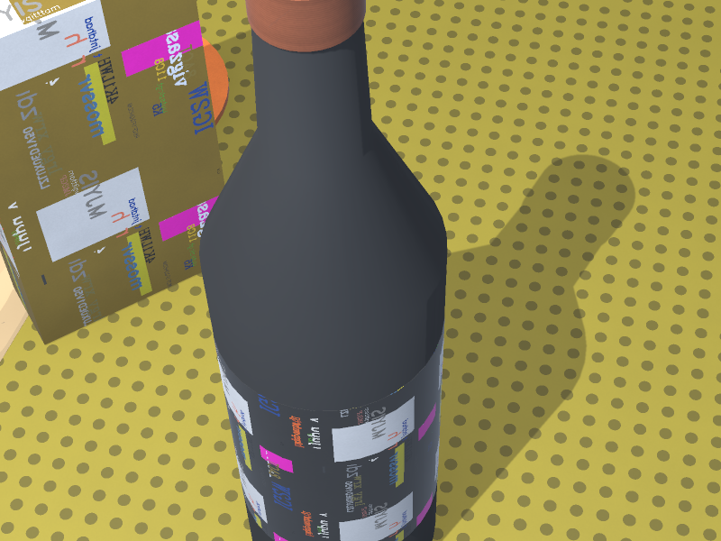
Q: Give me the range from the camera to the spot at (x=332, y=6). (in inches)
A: 13.6 inches
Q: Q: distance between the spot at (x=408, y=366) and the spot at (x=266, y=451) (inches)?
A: 2.6 inches
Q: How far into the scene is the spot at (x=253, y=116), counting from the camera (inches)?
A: 28.5 inches
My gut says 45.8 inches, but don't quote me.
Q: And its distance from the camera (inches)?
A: 28.5 inches
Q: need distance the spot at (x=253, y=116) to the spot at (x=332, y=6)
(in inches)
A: 15 inches
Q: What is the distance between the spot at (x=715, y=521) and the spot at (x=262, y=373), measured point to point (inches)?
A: 9.4 inches
